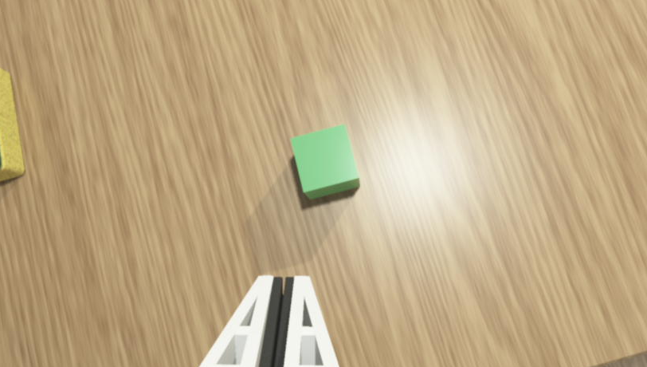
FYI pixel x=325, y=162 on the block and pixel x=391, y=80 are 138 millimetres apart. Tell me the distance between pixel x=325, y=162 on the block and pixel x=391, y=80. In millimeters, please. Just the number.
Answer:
138
